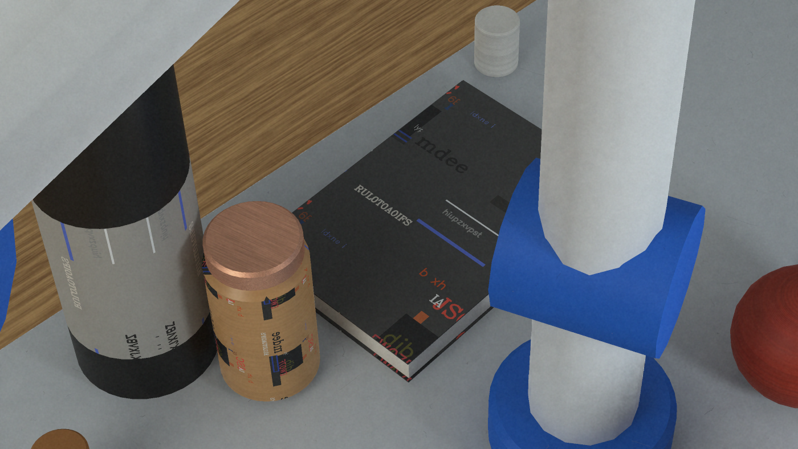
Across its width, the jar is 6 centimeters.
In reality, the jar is 6 centimeters wide.
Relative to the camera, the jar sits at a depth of 93 centimeters.
